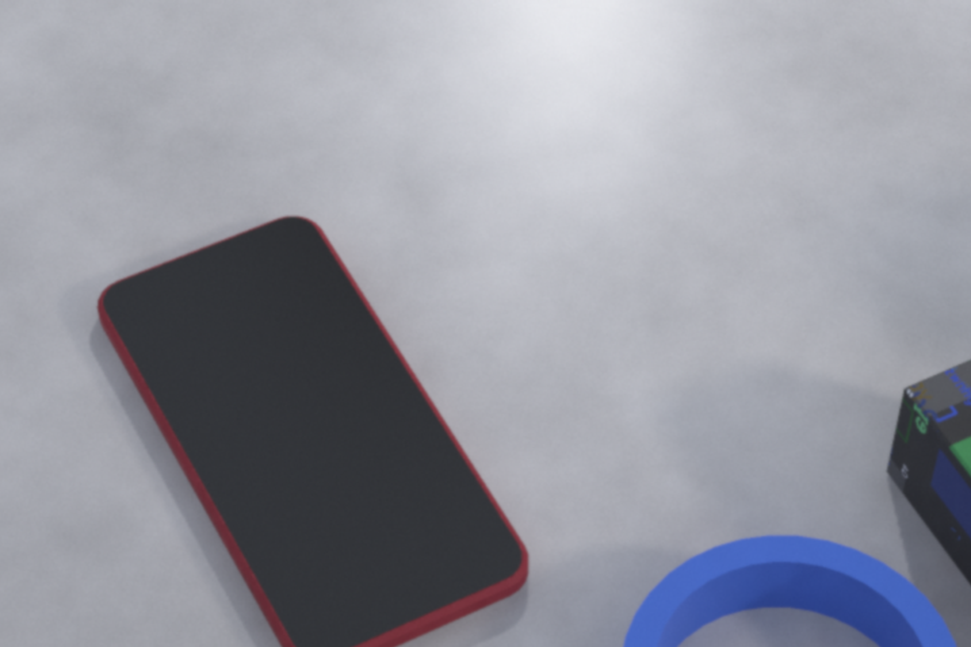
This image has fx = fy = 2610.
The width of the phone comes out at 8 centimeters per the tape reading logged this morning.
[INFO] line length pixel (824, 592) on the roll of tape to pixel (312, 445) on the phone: 17 centimeters
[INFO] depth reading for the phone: 81 centimeters
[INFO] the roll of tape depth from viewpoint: 78 centimeters
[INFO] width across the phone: 8 centimeters
